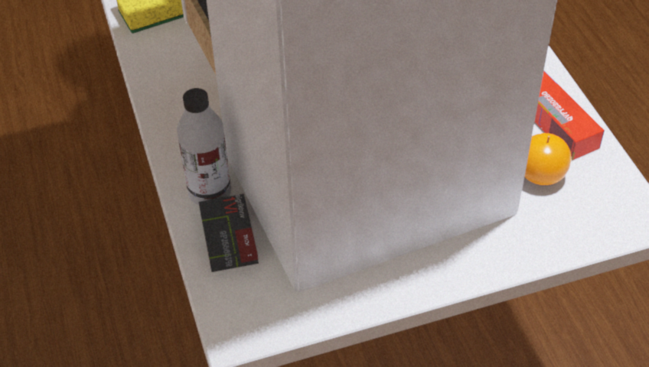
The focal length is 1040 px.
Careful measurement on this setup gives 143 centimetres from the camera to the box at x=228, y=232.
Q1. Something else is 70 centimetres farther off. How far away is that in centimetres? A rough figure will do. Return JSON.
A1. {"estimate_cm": 213}

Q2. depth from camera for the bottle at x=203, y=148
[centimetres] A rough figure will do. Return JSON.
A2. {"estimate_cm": 141}

